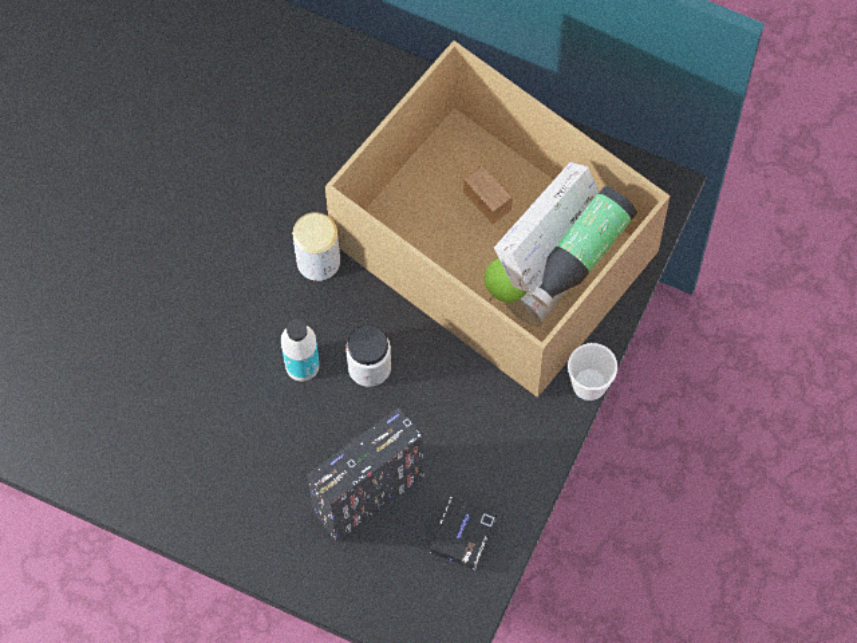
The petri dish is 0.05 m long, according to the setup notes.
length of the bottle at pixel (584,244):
0.2 m
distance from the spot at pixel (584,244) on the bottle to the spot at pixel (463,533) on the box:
0.46 m
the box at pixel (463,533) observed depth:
3.74 m
